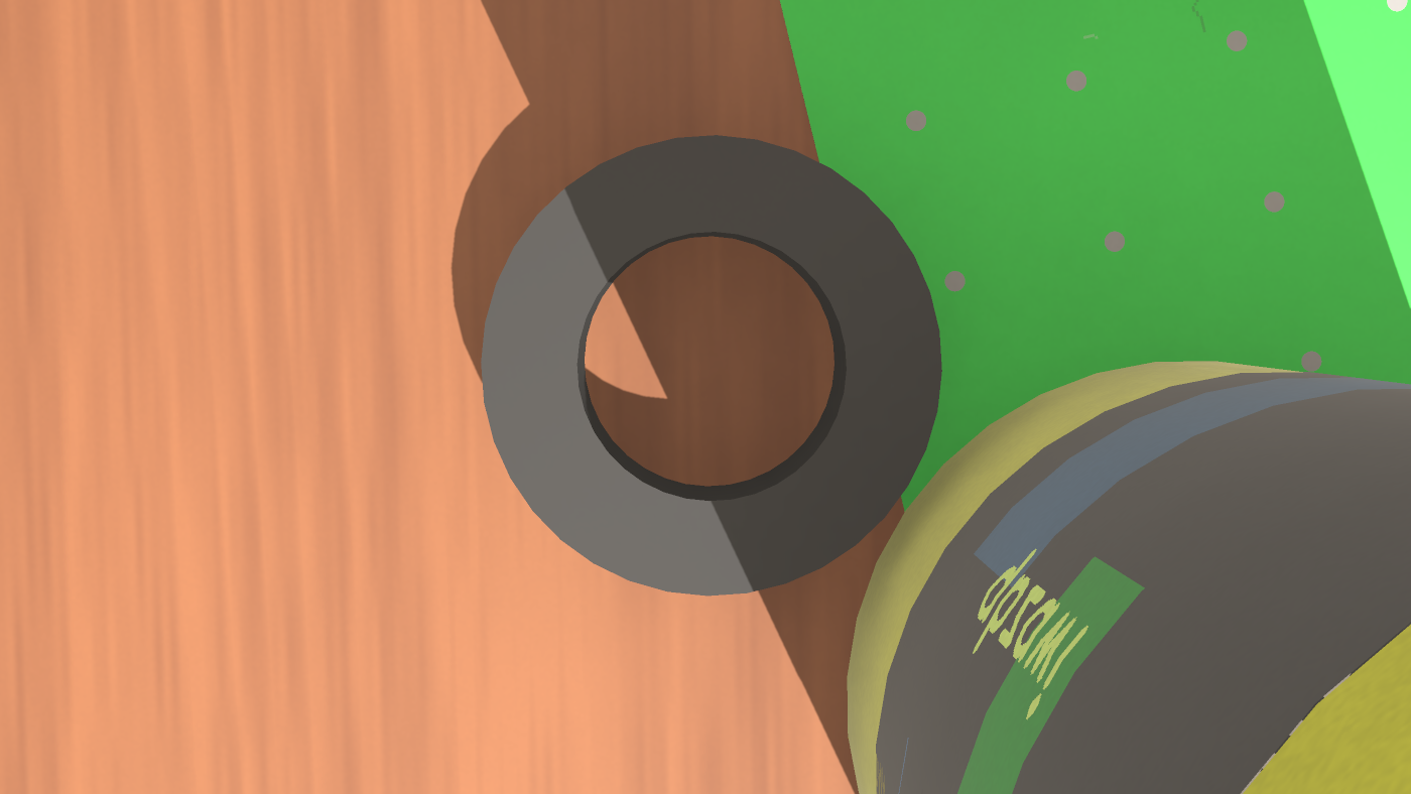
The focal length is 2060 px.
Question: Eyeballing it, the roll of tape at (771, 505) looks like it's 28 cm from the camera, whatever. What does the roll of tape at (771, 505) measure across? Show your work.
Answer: Depth ≈ 24.4 cm
Edges: (520, 492), (902, 238)
Size in the image = √((902 - 520)² + (492 - 238)²) = 459 px
Actual size = depth · size in the image / focal length = 24.4 · 459 / 2060 = 5.4 cm
